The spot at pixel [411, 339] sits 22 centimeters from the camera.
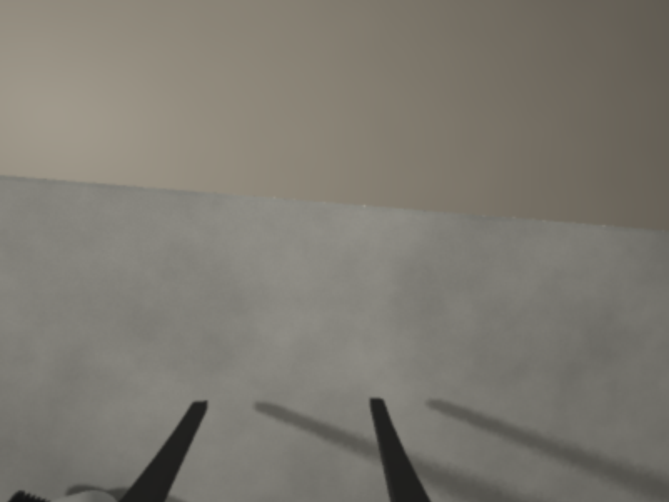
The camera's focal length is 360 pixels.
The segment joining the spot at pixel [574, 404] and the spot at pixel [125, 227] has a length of 28.9 centimeters.
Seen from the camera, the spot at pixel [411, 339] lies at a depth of 22 centimeters.
